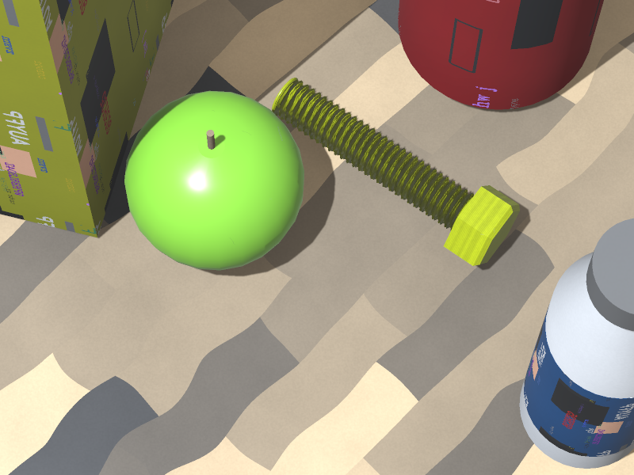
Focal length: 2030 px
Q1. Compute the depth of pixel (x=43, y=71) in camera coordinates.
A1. In camera coordinates, pixel (x=43, y=71) has a depth of 60 centimetres.

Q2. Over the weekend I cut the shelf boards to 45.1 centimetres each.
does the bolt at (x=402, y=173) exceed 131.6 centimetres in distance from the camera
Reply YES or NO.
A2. NO

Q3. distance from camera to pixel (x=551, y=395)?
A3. The distance from the camera to pixel (x=551, y=395) is 64.3 centimetres.

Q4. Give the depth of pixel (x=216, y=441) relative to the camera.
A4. Measured from the camera, pixel (x=216, y=441) is 69.2 centimetres away.

